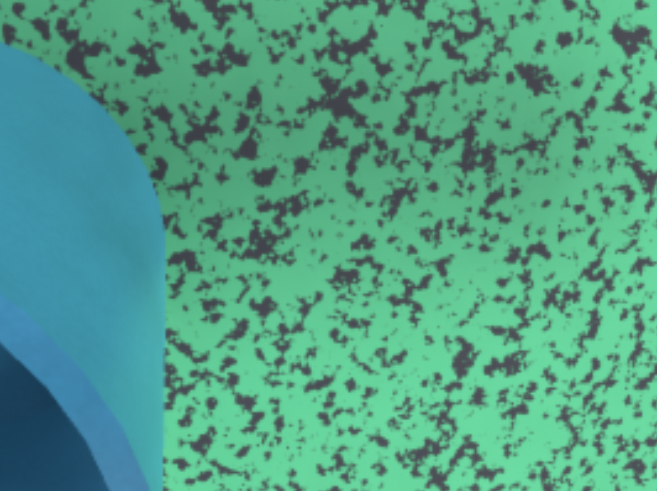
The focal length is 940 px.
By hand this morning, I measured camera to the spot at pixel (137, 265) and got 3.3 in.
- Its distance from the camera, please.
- 3.3 in.
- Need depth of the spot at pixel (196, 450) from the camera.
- ~5.2 in.
